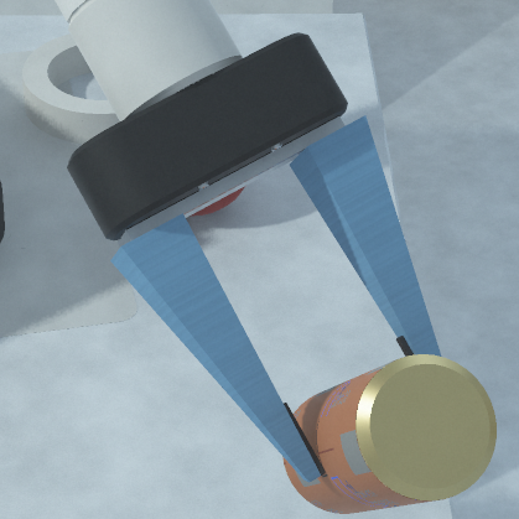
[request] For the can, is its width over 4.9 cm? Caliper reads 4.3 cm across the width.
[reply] Nope
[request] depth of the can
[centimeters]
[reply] 55.1 cm
